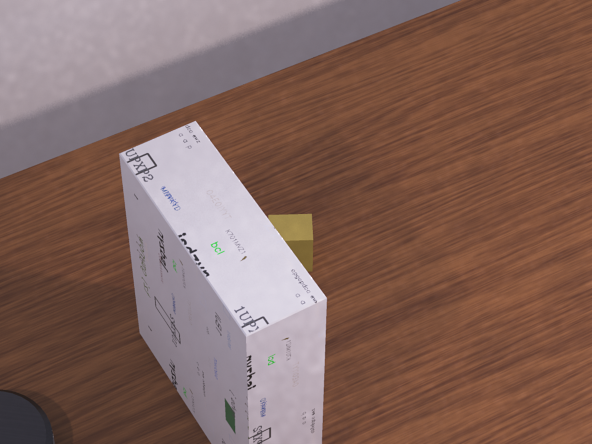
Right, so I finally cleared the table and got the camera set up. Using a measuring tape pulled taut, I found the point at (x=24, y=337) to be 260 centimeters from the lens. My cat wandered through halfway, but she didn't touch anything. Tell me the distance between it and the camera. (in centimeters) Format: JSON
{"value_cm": 260}
